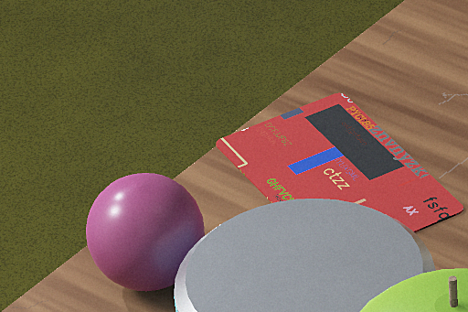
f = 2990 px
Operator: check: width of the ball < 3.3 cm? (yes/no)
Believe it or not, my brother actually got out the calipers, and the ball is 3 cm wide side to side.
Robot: Yes.
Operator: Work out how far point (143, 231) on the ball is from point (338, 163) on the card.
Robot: 8.6 cm.
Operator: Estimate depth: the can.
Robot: 80.2 cm.
